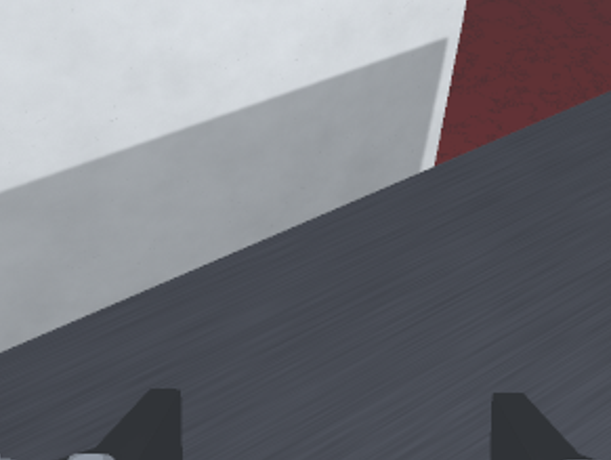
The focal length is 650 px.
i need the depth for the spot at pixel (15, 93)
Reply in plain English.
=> 43.2 centimeters.
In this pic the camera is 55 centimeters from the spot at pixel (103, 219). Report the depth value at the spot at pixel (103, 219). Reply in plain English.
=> The depth is 55 centimeters.
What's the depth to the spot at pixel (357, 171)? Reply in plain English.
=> It's 68.1 centimeters away.
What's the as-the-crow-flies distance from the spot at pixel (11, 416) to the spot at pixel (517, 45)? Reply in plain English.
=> I get 200.1 centimeters.
